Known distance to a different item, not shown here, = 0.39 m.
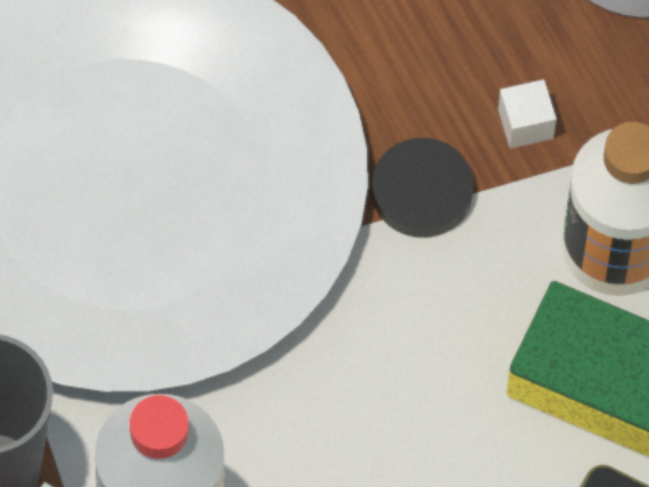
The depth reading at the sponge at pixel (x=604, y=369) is 2.84 m.
